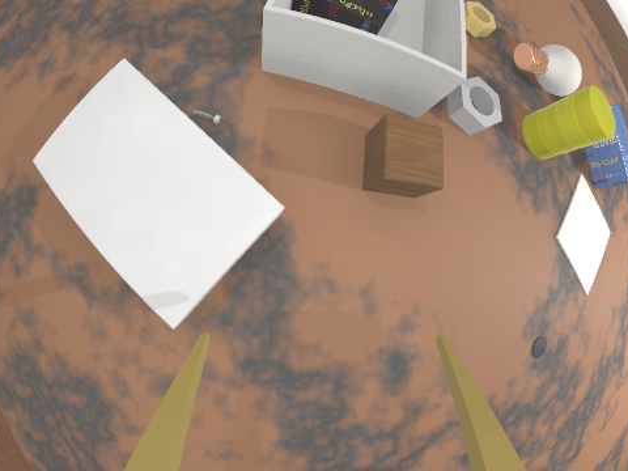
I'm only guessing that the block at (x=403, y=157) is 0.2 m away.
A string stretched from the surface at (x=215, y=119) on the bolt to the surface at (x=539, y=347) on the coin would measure 0.32 m.
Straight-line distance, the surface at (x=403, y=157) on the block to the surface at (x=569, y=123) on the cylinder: 0.15 m.
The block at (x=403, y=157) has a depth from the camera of 0.16 m.
